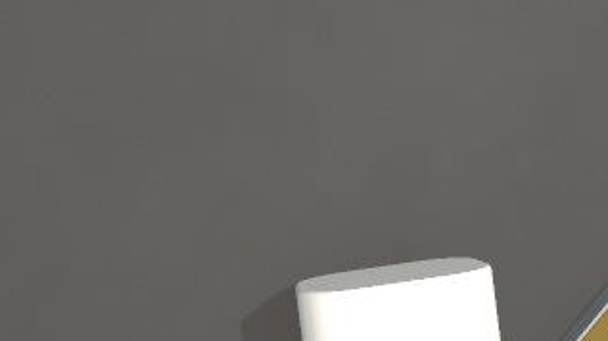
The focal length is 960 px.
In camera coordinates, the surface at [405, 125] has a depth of 25 centimetres.
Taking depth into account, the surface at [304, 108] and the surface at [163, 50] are 4 centimetres apart.
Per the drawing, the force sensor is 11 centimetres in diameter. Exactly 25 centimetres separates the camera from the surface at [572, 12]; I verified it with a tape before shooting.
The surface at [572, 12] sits 25 centimetres from the camera.
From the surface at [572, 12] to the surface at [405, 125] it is 5 centimetres.
